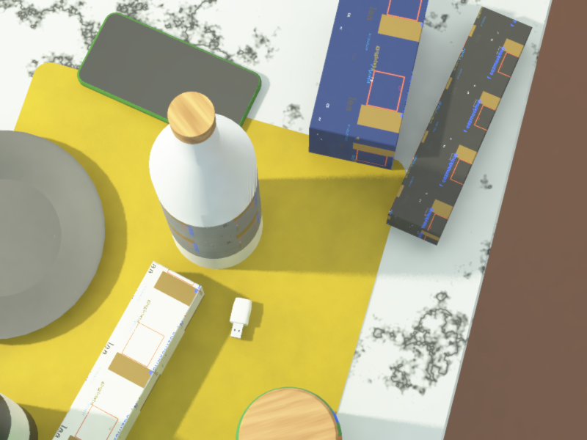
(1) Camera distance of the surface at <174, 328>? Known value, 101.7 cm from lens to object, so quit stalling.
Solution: The camera is 101.7 cm from the surface at <174, 328>.
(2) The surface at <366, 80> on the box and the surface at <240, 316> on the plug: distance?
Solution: 18.6 cm
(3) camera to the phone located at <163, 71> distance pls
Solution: It's 109 cm away.
